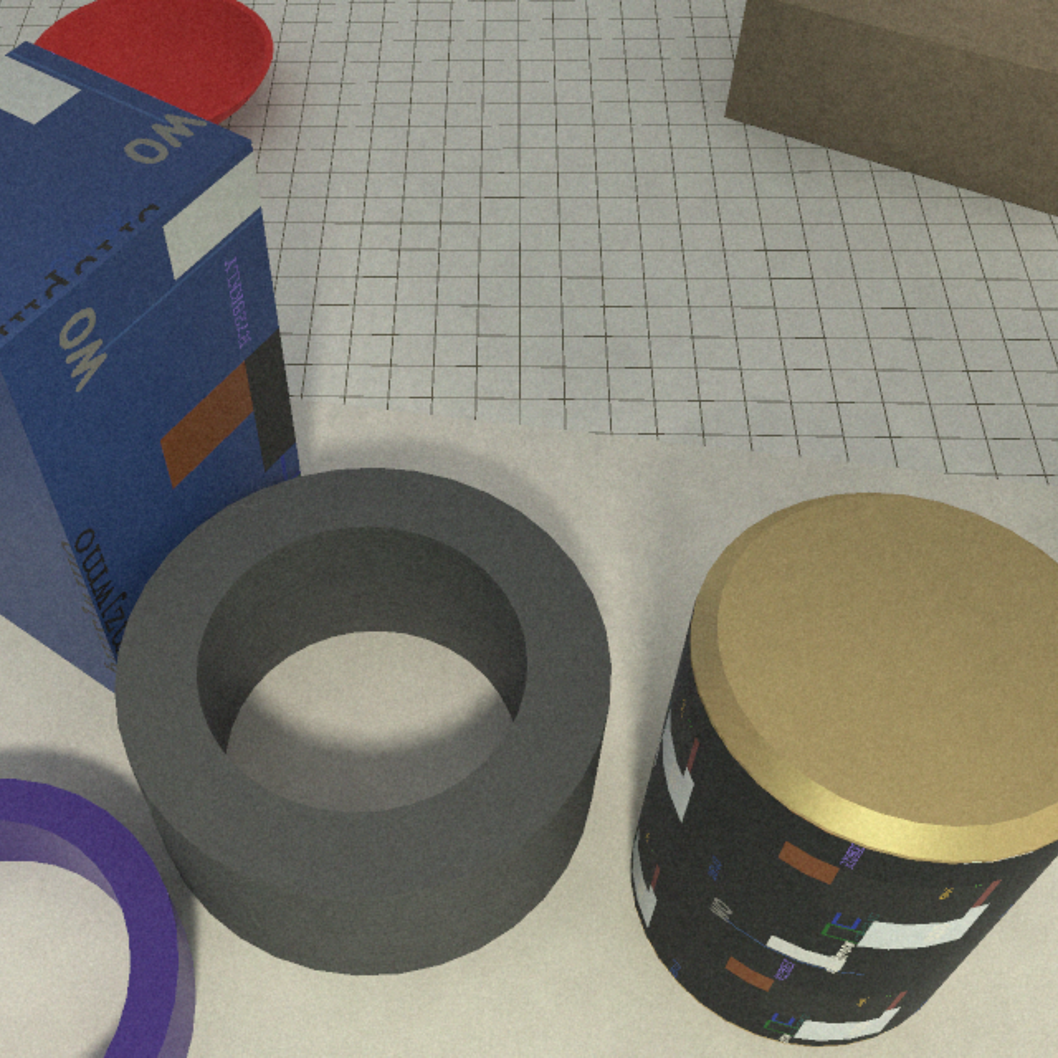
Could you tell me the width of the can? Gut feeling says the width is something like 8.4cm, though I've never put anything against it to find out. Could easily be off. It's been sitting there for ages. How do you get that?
Distance from the camera ≈ 23.3 cm
Edge pixels: (692, 615), (1013, 903)
Size in the image = √((1013 − 692)² + (903 − 615)²) = 431 px
Focal length ≈ 1330 px
Real size = distance from the camera × size in the image ÷ focal length = 23.3 × 431 ÷ 1330 = 7.6 cm
